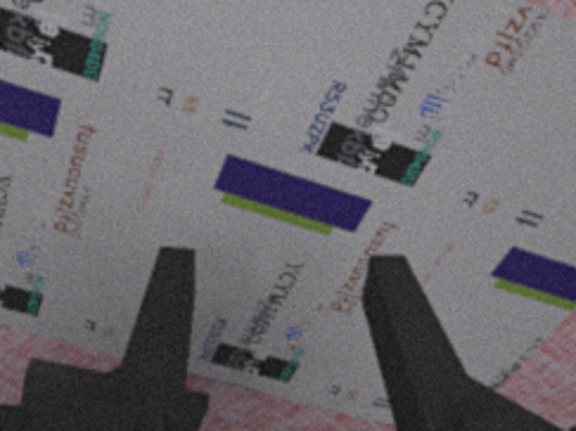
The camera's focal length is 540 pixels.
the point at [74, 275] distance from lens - 23 cm
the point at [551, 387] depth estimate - 28.9 cm
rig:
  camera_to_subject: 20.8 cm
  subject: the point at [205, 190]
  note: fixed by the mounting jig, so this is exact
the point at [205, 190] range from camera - 20.8 cm
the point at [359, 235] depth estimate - 22.6 cm
